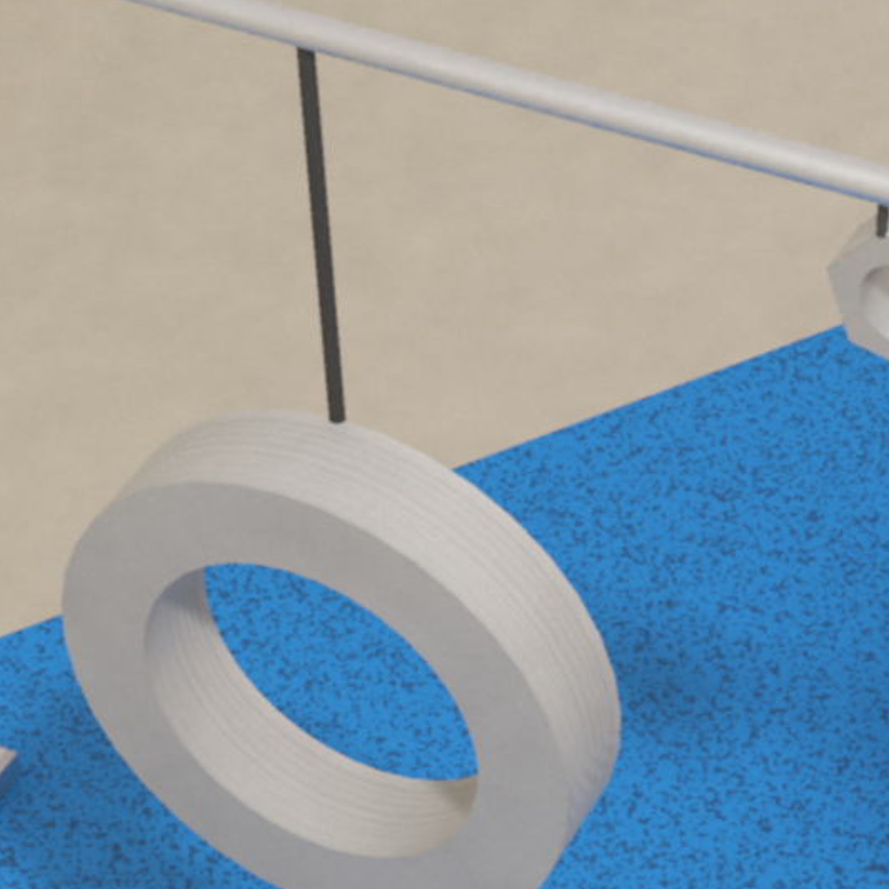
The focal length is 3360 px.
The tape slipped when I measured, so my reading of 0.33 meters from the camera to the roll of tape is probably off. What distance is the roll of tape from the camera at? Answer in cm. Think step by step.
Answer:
Actual size ≈ 11.1 cm
Endpoints: (105, 507), (579, 823)
Apparent size = √((579 − 105)² + (823 − 507)²) = 570 px
Distance from the camera = focal length × actual size / apparent size = 3360 × 11.1 / 570 = 65.4 cm
